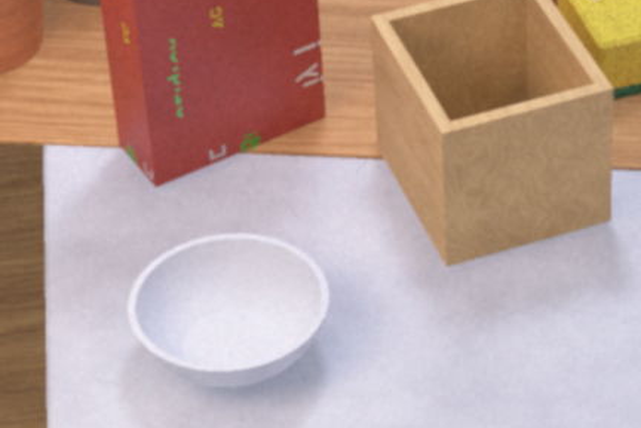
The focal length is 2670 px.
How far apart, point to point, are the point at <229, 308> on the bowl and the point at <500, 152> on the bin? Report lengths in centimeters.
14
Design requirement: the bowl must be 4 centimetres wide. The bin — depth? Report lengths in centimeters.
117
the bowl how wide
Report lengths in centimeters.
8
